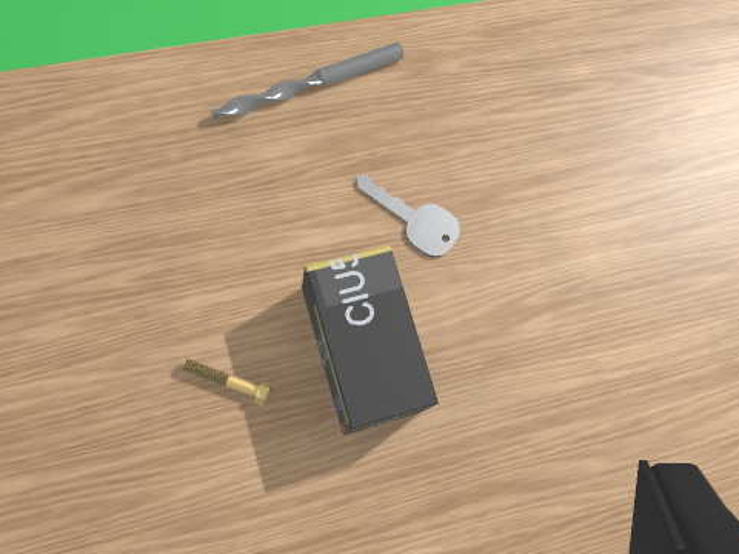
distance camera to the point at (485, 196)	42 centimeters
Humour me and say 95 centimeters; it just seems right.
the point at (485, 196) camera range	42 centimeters
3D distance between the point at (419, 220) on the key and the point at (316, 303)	8 centimeters
